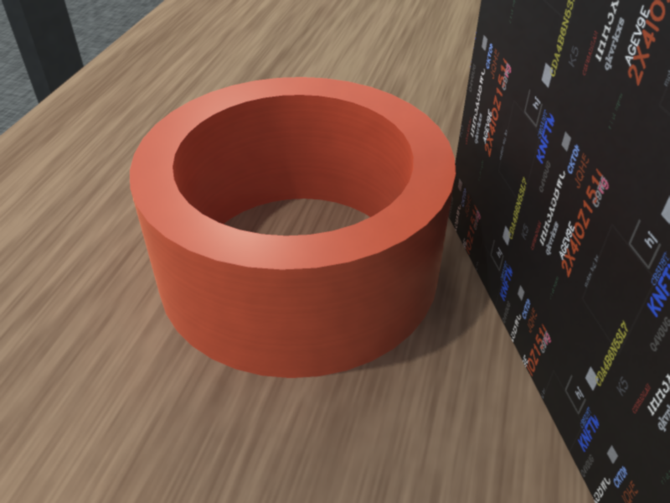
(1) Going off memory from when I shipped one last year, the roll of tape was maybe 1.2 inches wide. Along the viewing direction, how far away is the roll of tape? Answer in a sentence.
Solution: I'd estimate 6.6 inches.
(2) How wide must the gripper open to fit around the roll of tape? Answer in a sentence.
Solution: My estimate is 3.6 inches.
